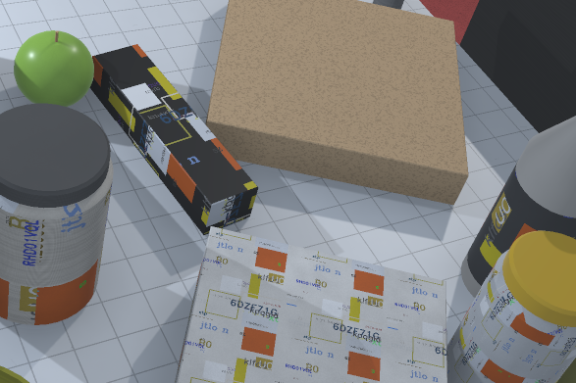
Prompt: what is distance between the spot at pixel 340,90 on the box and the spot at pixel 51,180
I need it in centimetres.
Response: 34.5

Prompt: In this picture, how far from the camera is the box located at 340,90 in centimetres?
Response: 87

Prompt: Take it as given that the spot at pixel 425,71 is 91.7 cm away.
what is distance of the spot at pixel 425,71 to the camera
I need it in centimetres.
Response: 91.7

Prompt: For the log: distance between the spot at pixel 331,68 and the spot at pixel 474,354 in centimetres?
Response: 32.2

